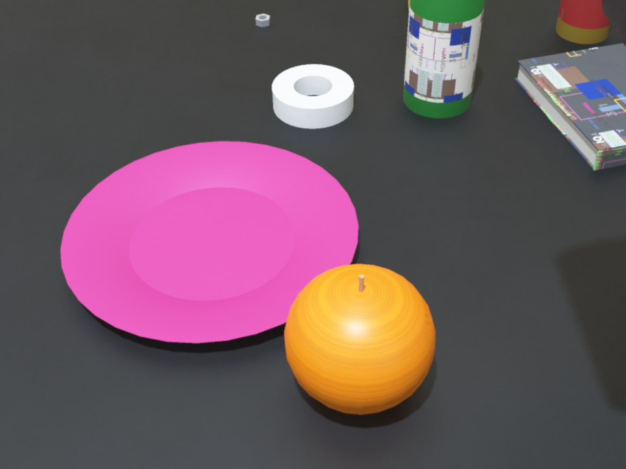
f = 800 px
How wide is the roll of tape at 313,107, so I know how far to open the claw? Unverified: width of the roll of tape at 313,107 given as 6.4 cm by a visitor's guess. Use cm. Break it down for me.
Distance from the camera ≈ 64.0 cm
Endpoints: (272, 96), (353, 96)
Apparent span = 353 - 272 = 81 px
Actual span = distance from the camera * apparent span / focal length = 64.0 * 81 / 800 = 6.5 cm
